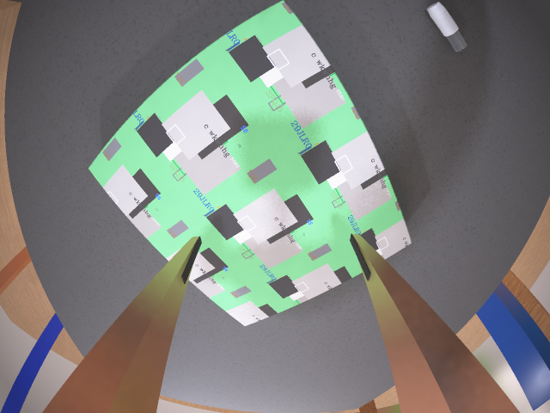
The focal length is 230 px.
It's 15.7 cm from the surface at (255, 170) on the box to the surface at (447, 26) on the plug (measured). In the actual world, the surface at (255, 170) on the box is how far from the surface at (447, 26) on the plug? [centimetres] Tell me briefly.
It's 15.7 centimetres, as stated.
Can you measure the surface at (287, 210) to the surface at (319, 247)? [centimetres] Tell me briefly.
It comes to 3.4 centimetres.
